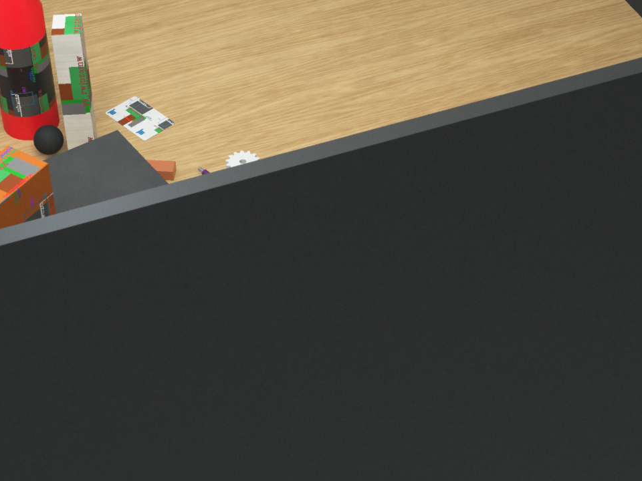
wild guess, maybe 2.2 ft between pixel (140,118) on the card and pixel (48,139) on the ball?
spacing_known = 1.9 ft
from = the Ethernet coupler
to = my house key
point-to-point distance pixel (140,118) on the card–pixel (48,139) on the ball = 0.5 ft
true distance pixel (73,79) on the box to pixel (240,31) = 1.2 ft
